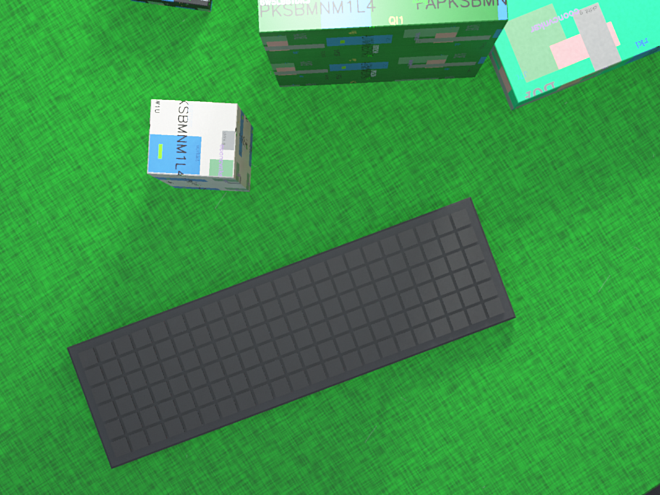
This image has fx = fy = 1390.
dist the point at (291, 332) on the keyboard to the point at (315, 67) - 0.272 meters.
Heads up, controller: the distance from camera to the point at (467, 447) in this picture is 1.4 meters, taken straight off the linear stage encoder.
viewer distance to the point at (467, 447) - 1.4 meters.
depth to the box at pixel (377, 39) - 1.158 meters.
